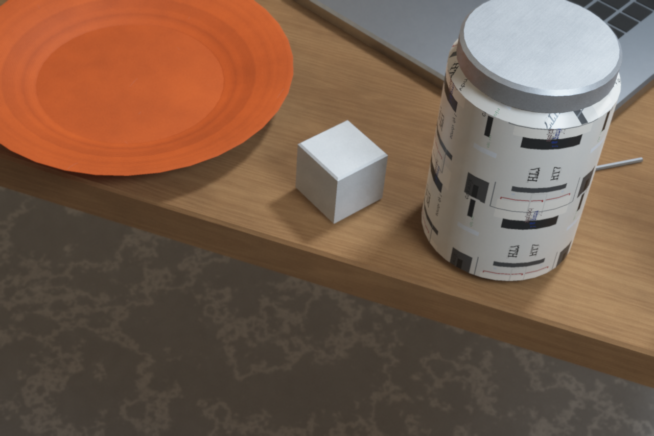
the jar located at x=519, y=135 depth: 22 inches
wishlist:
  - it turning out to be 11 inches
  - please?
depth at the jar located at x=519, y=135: 22 inches
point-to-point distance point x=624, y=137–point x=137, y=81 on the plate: 13 inches
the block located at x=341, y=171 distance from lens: 26 inches
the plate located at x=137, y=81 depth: 29 inches
